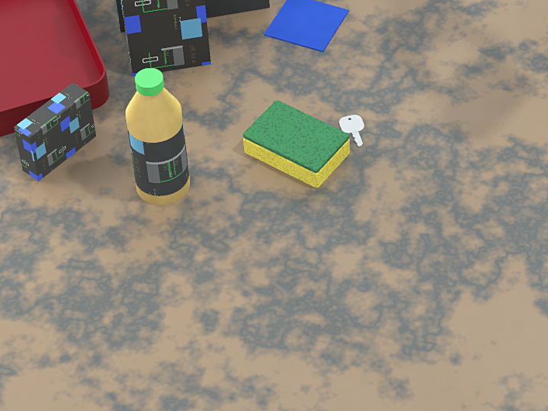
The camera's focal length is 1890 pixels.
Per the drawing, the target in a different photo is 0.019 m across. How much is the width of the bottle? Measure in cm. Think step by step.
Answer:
Depth: about 206.3 cm
Edge pixels: (129, 140), (184, 132)
Size in pixels = sqrt((184 - 129)^2 + (140 - 132)^2) = 56 px
Physical size = depth * size in pixels / focal length = 206.3 * 56 / 1890 = 6.1 cm
